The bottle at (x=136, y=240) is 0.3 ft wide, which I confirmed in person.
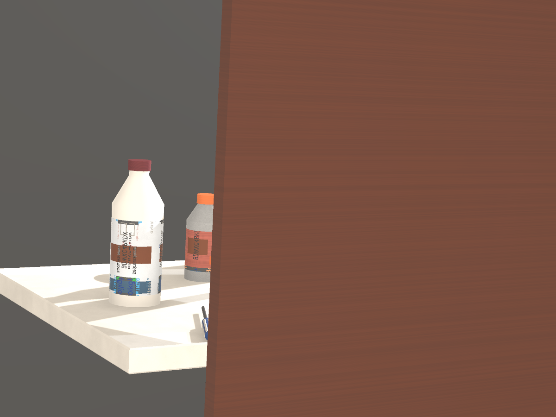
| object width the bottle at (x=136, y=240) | 0.3 ft |
